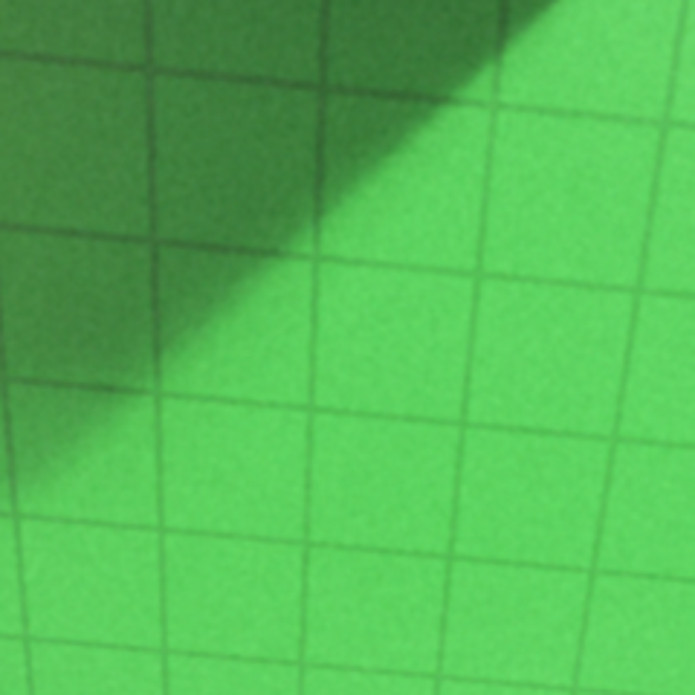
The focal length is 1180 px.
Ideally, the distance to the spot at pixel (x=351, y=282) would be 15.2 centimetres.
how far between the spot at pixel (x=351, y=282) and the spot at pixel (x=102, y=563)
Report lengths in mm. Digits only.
42
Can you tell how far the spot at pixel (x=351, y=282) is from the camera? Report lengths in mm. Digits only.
116
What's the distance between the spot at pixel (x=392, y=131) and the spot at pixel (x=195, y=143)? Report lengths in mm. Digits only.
18
